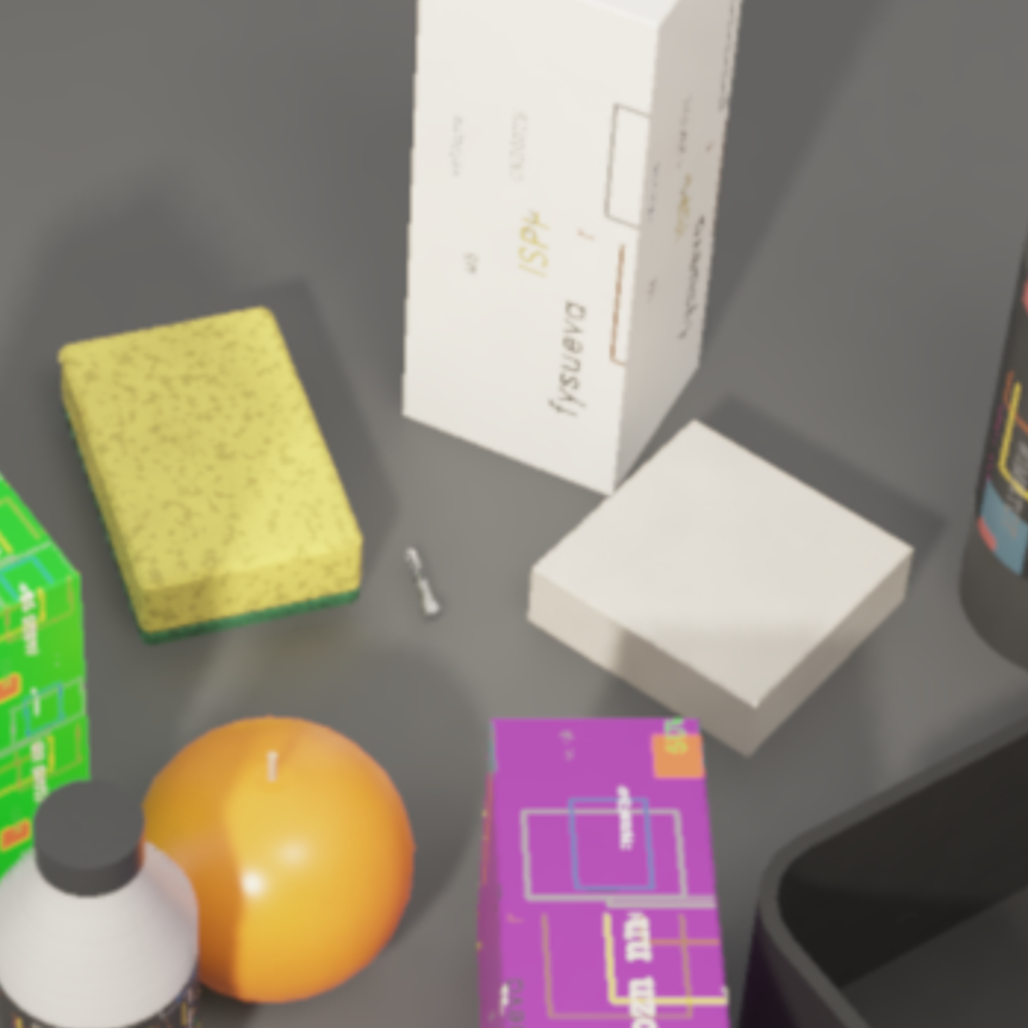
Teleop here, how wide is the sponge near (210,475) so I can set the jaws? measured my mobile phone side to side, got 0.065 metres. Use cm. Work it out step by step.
Distance ≈ 124.5 cm
Opposite edges: (97, 511), (318, 438)
Span in pixels = √((318 − 97)² + (511 − 438)²) = 233 px
Focal length ≈ 3830 px
Physical span = distance × span in pixels ÷ focal length = 124.5 × 233 ÷ 3830 = 7.6 cm
